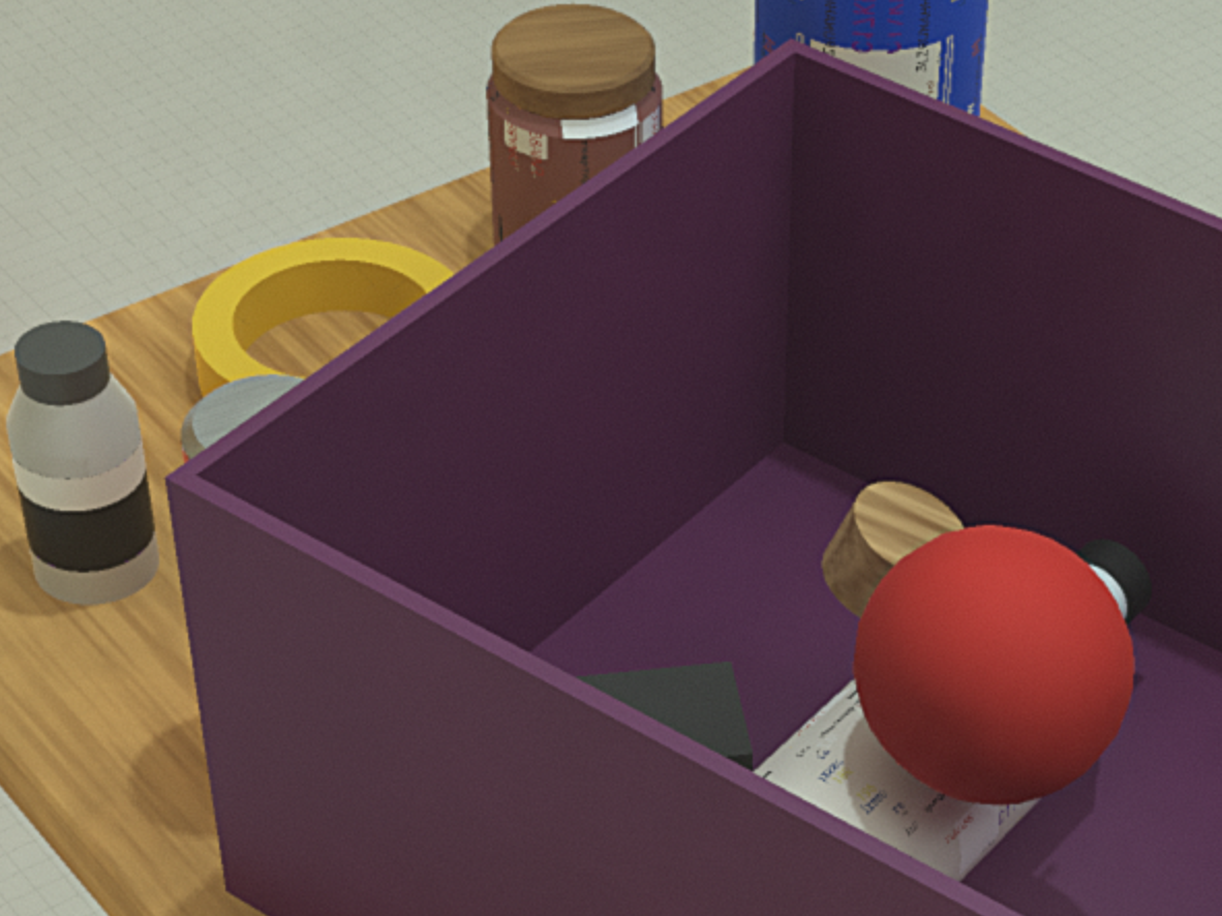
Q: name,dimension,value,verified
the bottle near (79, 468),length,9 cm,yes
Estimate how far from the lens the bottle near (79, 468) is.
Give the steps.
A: True size ≈ 9.0 cm (your figure)
Edges: (53, 321), (105, 602)
Size in the image = sqrt((105 - 53)^2 + (602 - 321)^2) = 286 px
Focal length ≈ 3130 px
Depth = focal length * true size / size in the image = 3130 * 9.0 / 286 = 98.5 cm
